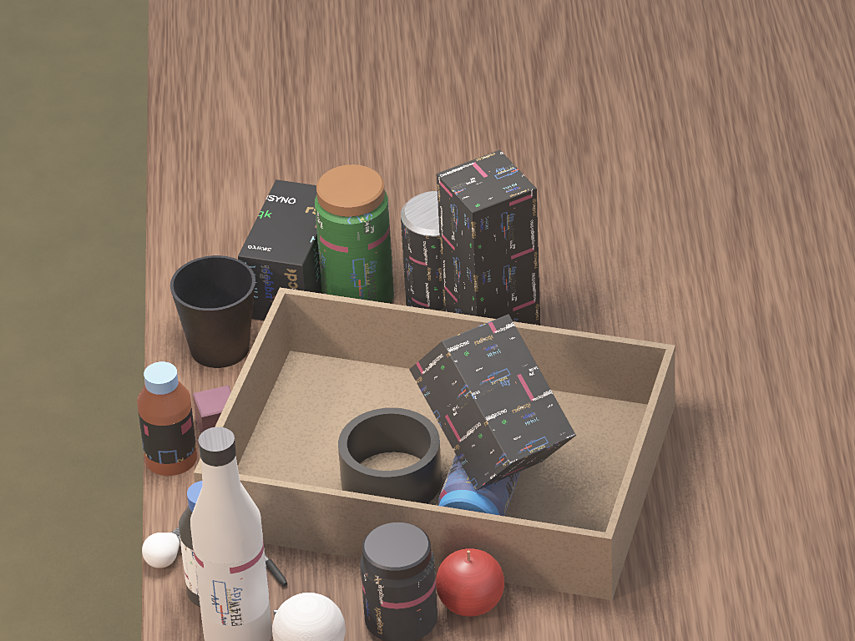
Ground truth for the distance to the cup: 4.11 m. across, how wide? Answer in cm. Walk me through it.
Distance from the camera = 411.0 cm (given)
Endpoints: (178, 311), (251, 311)
Apparent span = 251 - 178 = 73 px
Focal length ~ 3460 px
Physical span = distance from the camera * apparent span / focal length = 411.0 * 73 / 3460 = 8.7 cm
